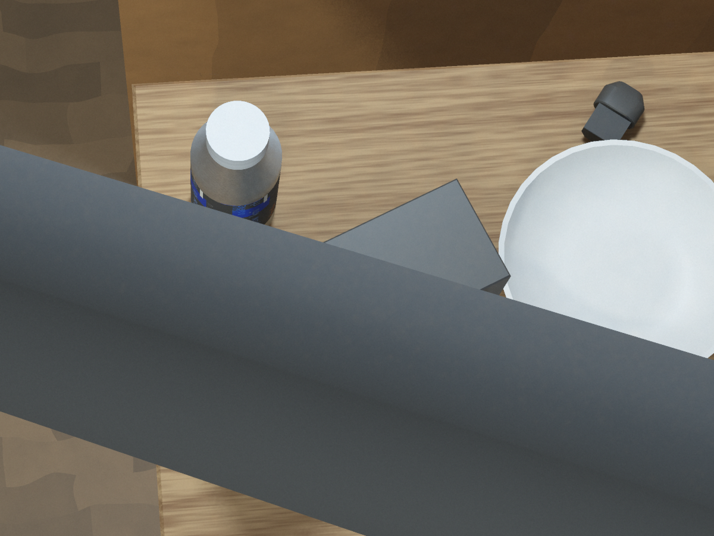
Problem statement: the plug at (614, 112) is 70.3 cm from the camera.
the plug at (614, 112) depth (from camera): 70.3 cm.
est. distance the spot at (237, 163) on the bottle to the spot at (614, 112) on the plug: 16.9 cm.
